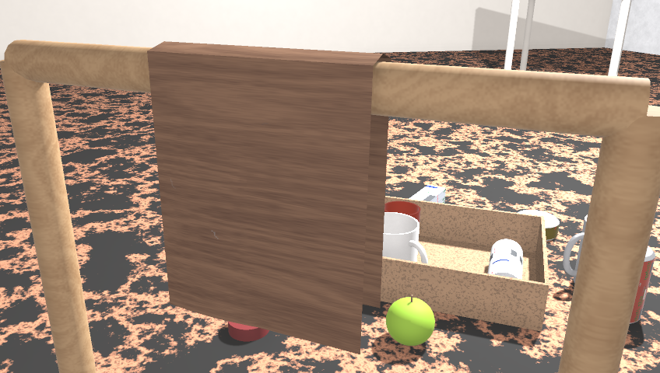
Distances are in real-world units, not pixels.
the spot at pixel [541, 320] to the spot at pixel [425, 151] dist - 916 mm.
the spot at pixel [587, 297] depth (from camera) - 263 mm.
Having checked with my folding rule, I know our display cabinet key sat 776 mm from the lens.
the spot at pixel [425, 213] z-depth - 1054 mm.
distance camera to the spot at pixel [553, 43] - 4561 mm.
